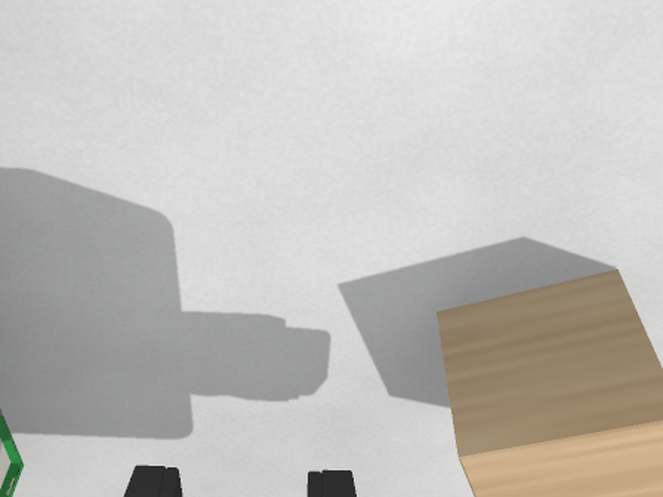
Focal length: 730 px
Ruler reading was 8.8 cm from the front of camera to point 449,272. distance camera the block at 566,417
7.5 cm

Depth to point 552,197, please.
8.1 cm

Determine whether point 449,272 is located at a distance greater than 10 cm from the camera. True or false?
False

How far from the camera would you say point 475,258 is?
8.6 cm

